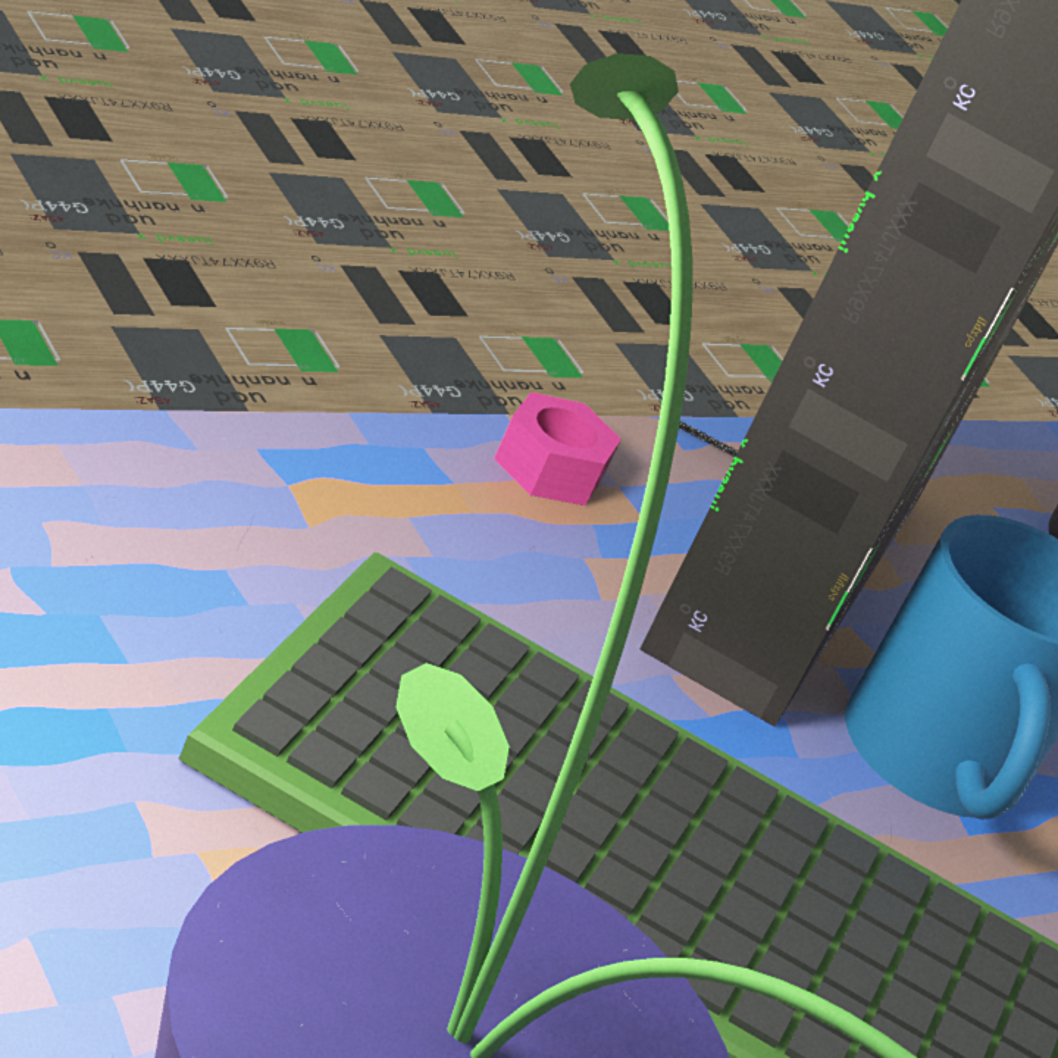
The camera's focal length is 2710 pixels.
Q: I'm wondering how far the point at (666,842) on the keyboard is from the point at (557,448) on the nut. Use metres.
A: Roughly 0.202 m.
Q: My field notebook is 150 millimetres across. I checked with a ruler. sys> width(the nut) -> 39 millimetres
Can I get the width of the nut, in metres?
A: 0.039 m wide.
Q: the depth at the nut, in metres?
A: The depth is 0.994 m.
